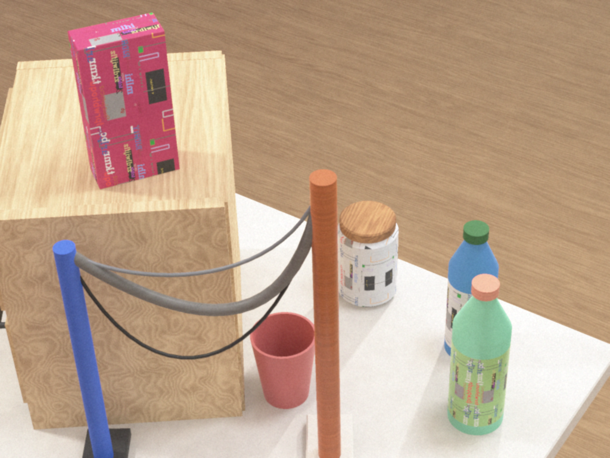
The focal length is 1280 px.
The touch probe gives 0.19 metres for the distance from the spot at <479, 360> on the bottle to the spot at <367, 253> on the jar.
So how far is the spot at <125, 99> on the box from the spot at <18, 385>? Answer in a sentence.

Between the spot at <125, 99> on the box and the spot at <18, 385>, the distance is 0.35 metres.

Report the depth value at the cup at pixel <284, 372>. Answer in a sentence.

The range from the camera to the cup at pixel <284, 372> is 1.14 metres.

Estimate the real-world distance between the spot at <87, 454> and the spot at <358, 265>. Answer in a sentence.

The direct distance between the spot at <87, 454> and the spot at <358, 265> works out to 0.31 metres.

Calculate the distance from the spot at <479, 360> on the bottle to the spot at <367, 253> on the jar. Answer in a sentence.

The 3D distance between the spot at <479, 360> on the bottle and the spot at <367, 253> on the jar comes to 0.19 metres.

